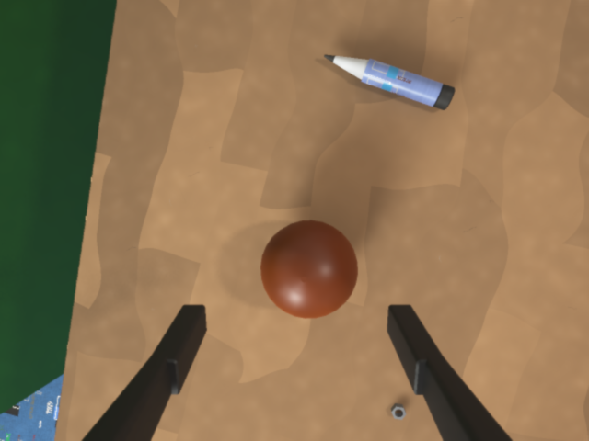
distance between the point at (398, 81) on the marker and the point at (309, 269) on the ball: 14 centimeters
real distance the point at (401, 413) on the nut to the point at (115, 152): 31 centimeters
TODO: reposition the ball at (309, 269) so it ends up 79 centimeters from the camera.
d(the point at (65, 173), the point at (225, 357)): 60 centimeters
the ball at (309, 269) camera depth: 23 centimeters
